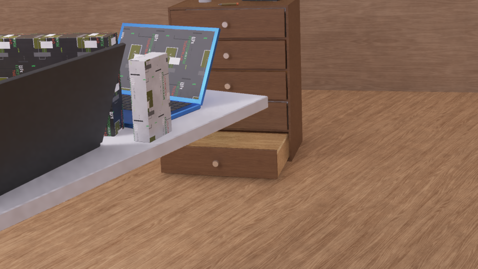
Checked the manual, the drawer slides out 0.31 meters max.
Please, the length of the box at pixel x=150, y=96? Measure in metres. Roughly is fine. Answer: 0.2 meters
